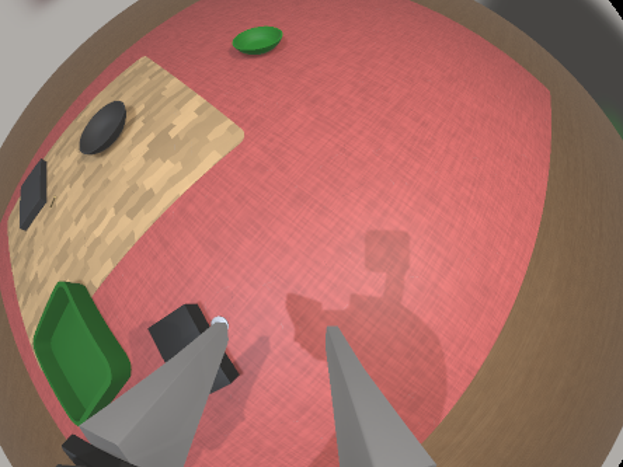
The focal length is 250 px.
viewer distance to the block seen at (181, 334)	18.9 cm
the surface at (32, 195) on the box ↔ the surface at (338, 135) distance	56.2 cm
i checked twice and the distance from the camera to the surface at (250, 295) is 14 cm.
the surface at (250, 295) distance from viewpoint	14 cm
